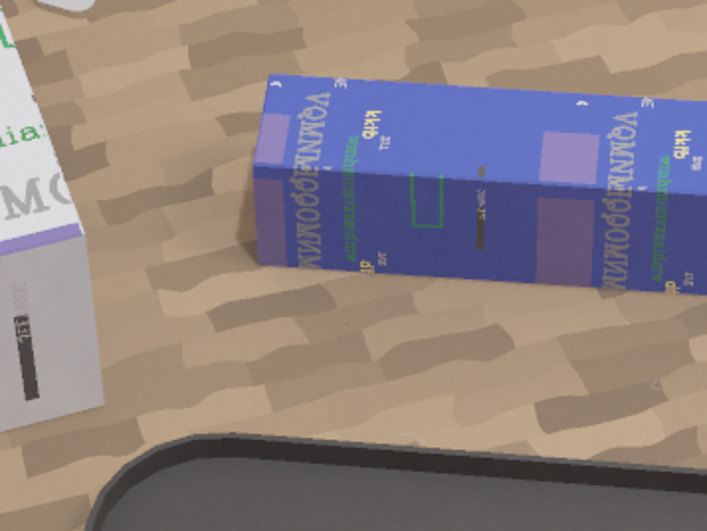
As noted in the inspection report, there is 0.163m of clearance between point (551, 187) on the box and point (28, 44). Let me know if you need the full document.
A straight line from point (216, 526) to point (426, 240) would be 0.093m long.
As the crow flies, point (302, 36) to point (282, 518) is 0.162m.
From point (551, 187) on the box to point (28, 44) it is 0.163m.
